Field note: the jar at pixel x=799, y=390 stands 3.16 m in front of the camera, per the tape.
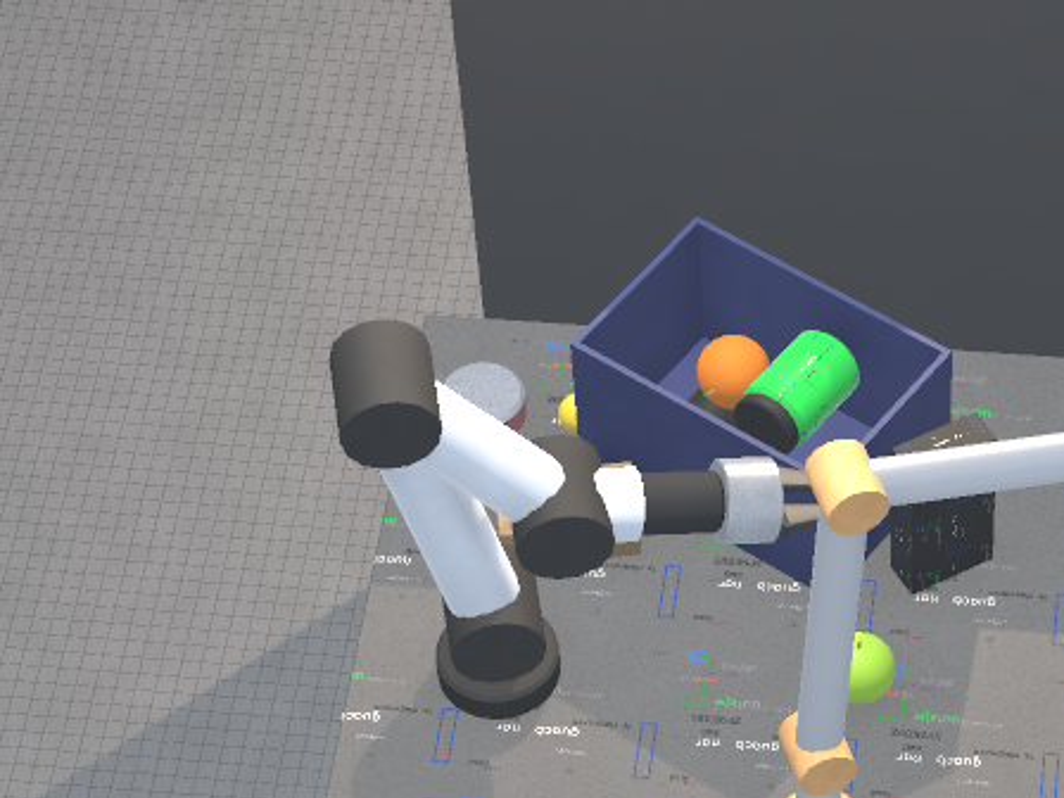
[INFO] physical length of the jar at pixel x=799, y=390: 0.09 m.
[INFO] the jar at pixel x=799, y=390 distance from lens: 3.16 m.
